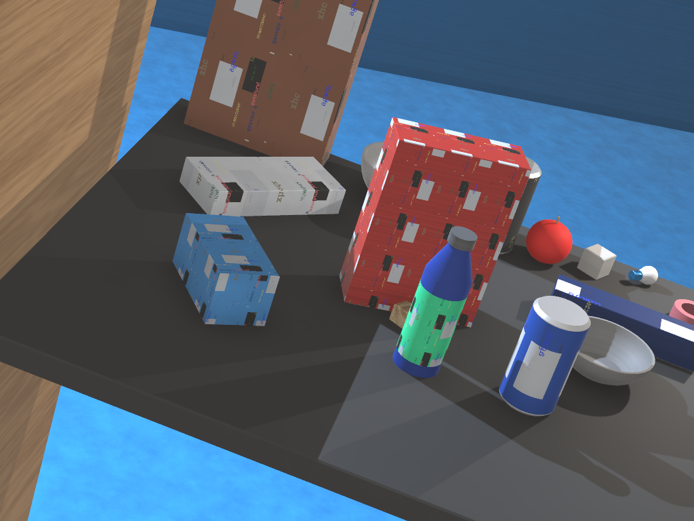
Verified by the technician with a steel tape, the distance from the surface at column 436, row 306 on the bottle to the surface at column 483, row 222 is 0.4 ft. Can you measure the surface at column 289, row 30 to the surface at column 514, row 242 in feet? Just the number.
1.1
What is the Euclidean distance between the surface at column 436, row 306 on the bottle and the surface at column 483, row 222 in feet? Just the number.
0.4
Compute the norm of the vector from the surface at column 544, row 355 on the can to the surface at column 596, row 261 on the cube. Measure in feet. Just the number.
1.1
